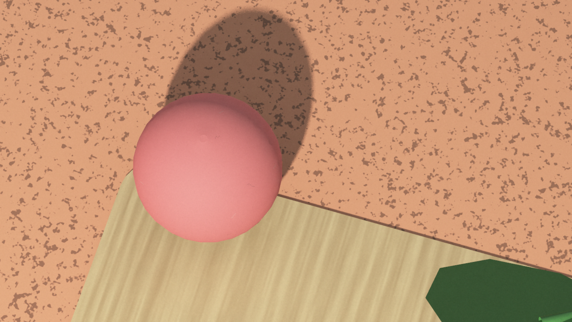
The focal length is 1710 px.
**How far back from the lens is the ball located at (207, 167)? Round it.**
62 cm

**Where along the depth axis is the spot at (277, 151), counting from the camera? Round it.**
64 cm

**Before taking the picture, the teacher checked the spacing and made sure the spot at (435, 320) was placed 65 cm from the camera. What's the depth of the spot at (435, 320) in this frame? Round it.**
65 cm

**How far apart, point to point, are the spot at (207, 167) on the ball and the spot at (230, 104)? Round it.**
3 cm

